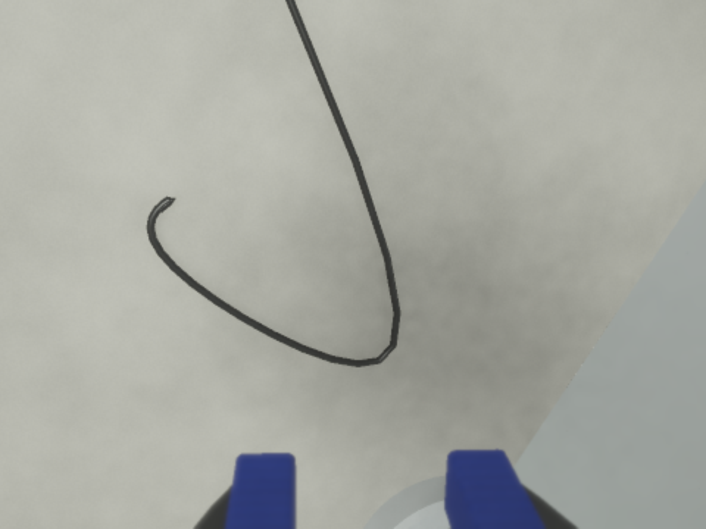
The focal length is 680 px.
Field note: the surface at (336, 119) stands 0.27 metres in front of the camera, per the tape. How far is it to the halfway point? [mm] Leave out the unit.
135

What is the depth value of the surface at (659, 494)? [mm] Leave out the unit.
1325

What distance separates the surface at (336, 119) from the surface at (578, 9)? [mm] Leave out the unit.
112

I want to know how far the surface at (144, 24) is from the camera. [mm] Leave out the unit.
241

